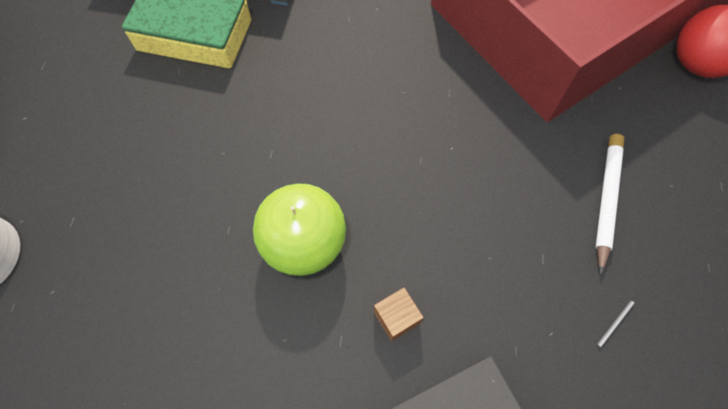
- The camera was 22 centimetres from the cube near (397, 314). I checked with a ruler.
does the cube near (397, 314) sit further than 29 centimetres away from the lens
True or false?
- false
